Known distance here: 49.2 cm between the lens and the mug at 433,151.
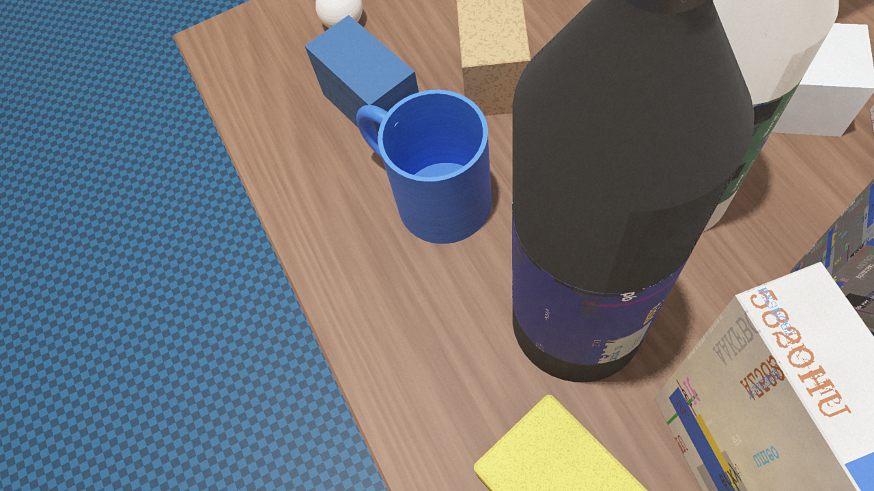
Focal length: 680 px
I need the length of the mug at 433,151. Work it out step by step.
Distance from the camera ≈ 49.2 cm (given)
Edges: (414, 93), (451, 242)
Size in pixels = sqrt((451 - 414)^2 + (242 - 93)^2) = 154 px
Real size = distance from the camera * size in pixels / focal length = 49.2 * 154 / 680 = 11.1 cm
